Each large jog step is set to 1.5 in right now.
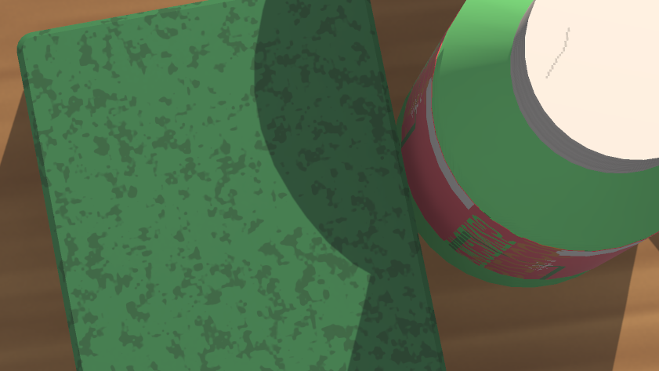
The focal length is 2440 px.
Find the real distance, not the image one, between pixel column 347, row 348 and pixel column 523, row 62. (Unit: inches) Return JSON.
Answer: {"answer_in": 2.9}
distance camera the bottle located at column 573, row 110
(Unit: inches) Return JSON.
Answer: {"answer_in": 13}
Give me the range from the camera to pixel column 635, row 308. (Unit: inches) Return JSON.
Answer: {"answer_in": 16.8}
